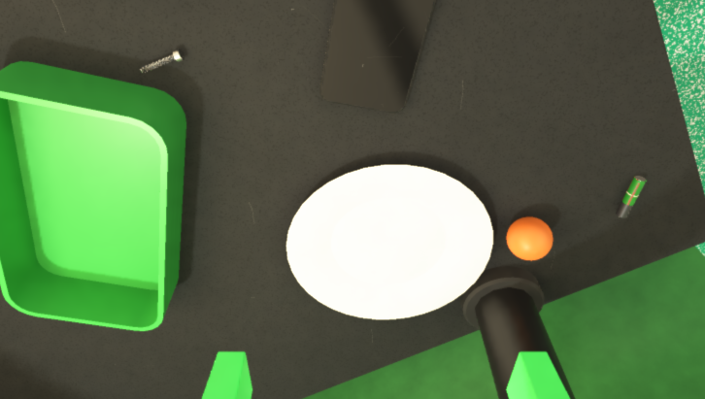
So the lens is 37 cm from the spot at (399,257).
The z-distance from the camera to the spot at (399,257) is 37 cm.
